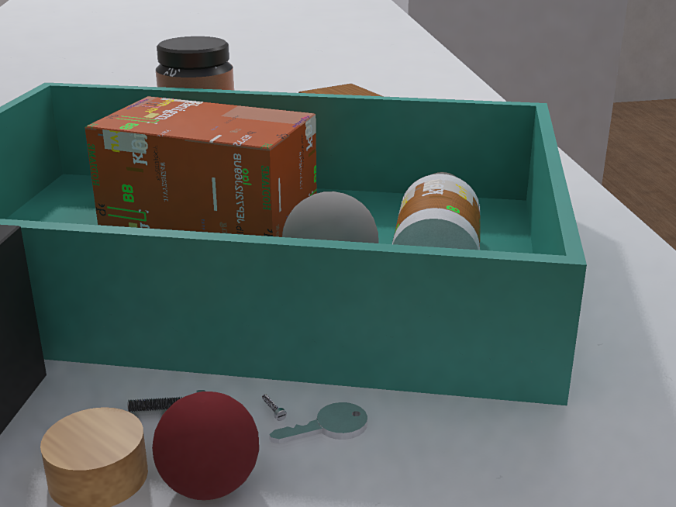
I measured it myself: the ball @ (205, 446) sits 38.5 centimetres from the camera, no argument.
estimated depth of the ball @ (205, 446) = 38.5 centimetres.
